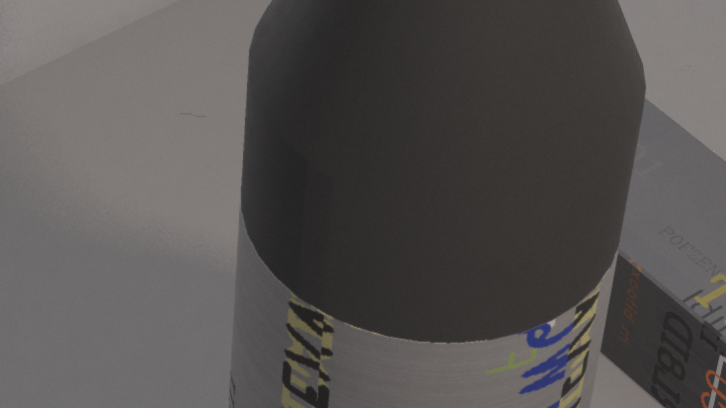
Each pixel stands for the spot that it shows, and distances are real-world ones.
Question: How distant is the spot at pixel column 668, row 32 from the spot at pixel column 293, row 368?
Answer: 313 mm

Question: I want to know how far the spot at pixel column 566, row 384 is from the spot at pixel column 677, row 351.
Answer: 159 mm

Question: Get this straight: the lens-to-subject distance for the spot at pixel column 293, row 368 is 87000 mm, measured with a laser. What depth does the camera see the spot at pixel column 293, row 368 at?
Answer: It looks closer to 591 mm, so I'd double-check that 87000 mm.

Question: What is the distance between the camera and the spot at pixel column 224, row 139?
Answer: 829 mm

